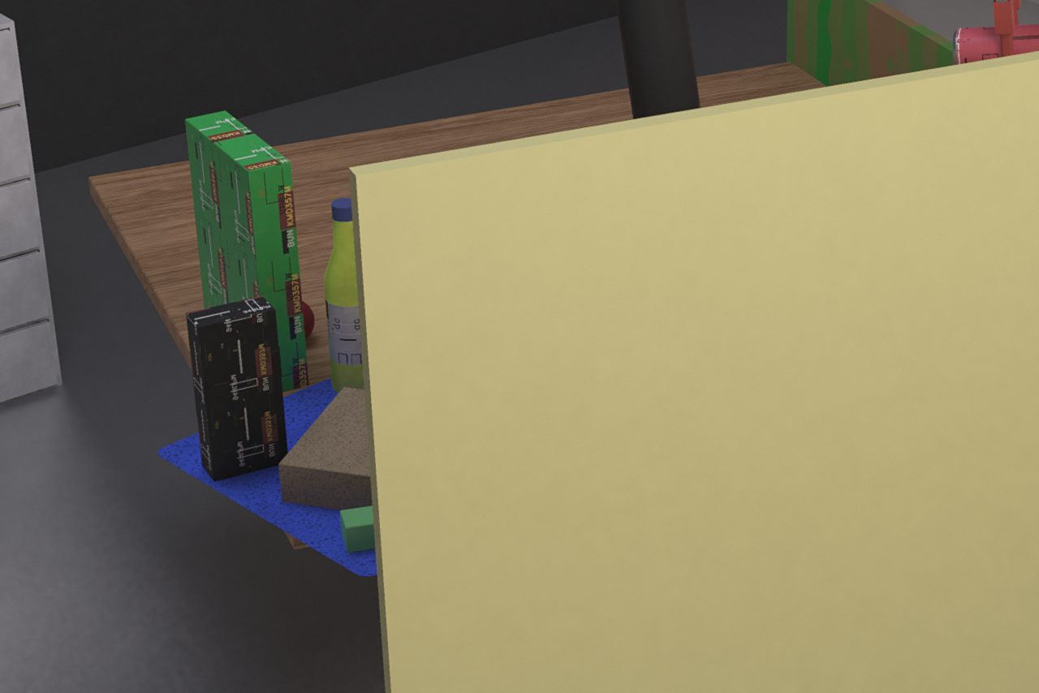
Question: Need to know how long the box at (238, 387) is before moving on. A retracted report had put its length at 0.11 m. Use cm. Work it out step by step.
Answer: Depth ≈ 256.6 cm
Edge pixels: (229, 302), (247, 472)
Apparent span = √((247 - 229)² + (472 - 302)²) = 171 px
Focal length ≈ 2360 px
Real span = depth · apparent span / focal length = 256.6 · 171 / 2360 = 18.6 cm
